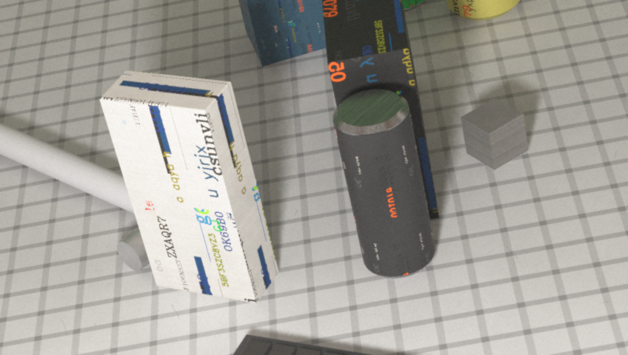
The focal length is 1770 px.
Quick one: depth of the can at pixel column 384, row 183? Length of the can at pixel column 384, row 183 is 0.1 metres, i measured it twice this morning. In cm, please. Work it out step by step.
Actual span ≈ 10.0 cm, as given
Endpoints: (366, 90), (403, 276)
Apparent span = √((403 - 366)² + (276 - 90)²) = 190 px
Distance = focal length · actual span / apparent span = 1770 · 10.0 / 190 = 93.2 cm
